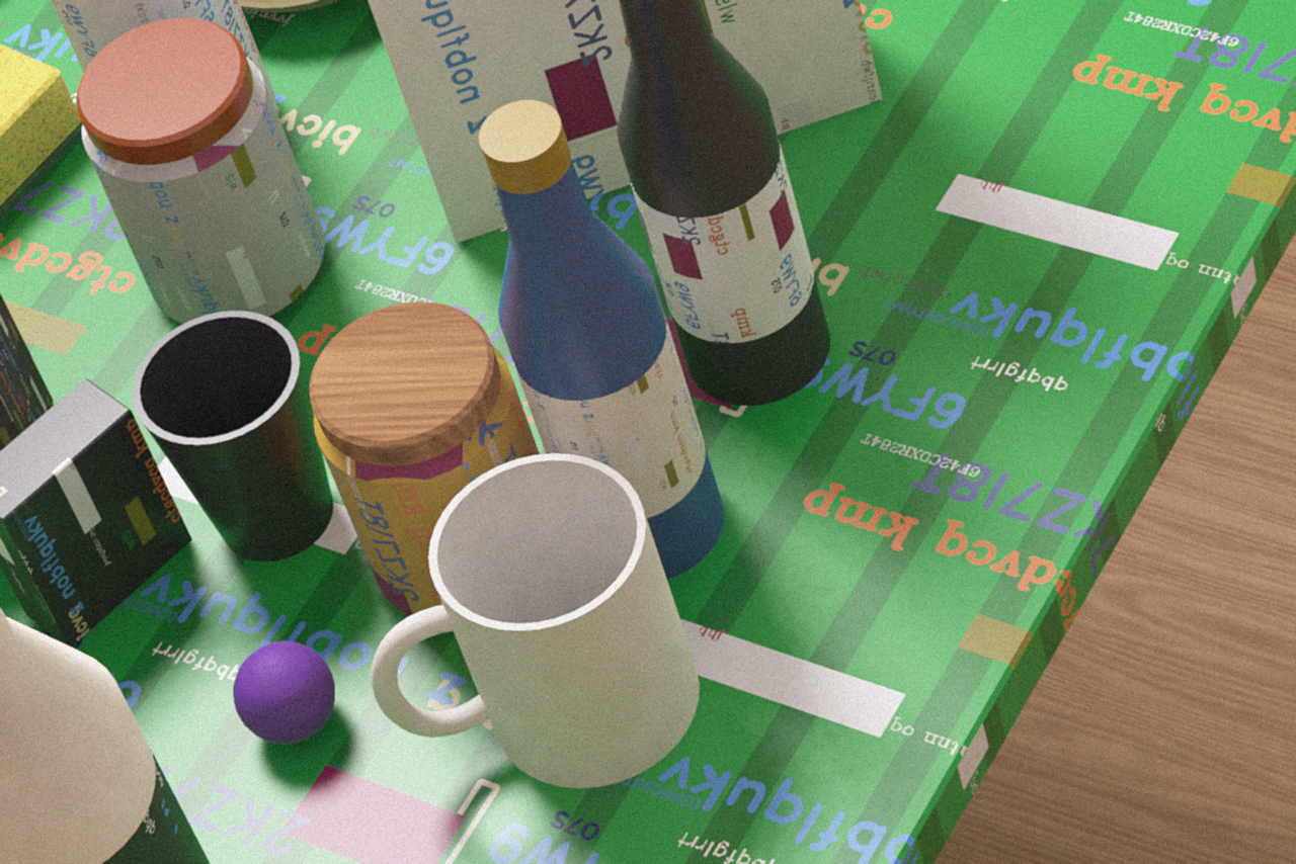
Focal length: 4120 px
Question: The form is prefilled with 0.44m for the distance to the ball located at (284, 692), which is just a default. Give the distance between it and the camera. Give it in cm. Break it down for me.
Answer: True span: about 3.9 cm
Endpoints: (233, 692), (334, 692)
Span in pixels = 334 - 233 = 101 px
Distance = focal length * true span / span in pixels = 4120 * 3.9 / 101 = 159.1 cm
